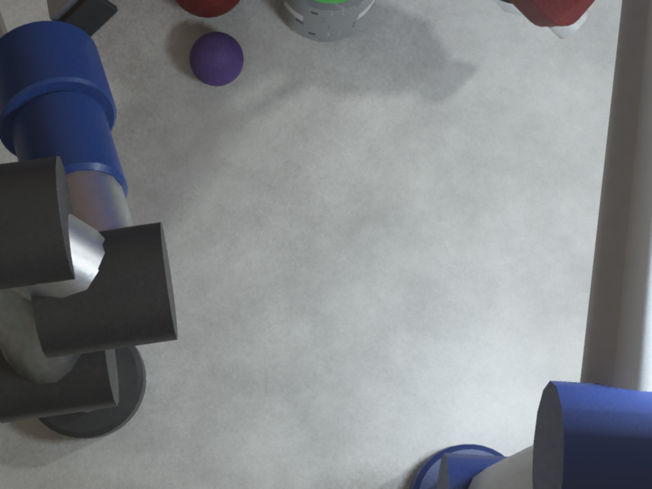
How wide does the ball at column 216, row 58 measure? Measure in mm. 42 millimeters
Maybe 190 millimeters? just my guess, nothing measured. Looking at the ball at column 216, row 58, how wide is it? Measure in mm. 42 millimeters
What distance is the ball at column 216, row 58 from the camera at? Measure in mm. 1093 millimeters
